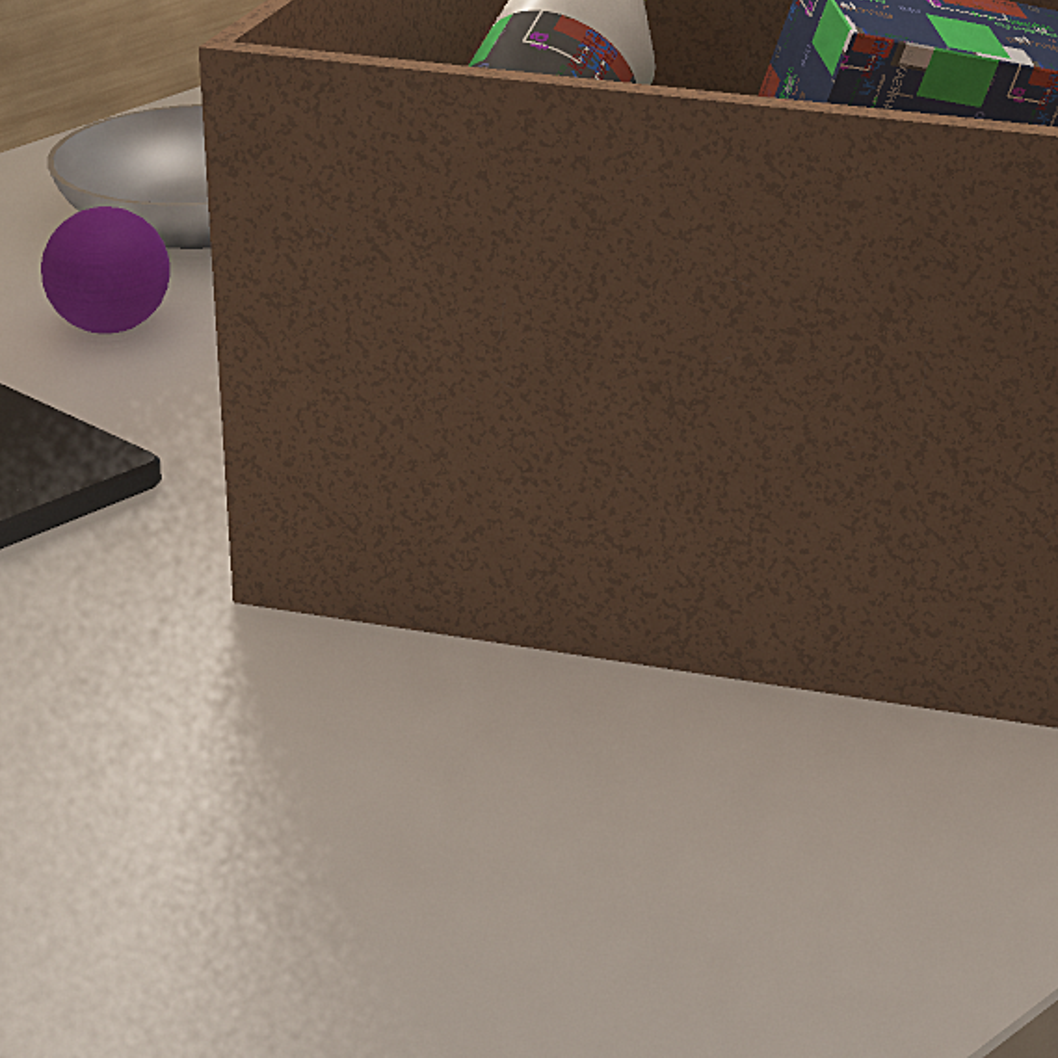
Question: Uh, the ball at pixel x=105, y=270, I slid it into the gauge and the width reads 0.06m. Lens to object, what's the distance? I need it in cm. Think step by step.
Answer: Actual span: about 6.0 cm (from the question)
Edges: (41, 269), (170, 269)
Span in pixels = 170 - 41 = 129 px
Focal length: about 3440 px
Distance = focal length * actual span / span in pixels = 3440 * 6.0 / 129 = 160.0 cm
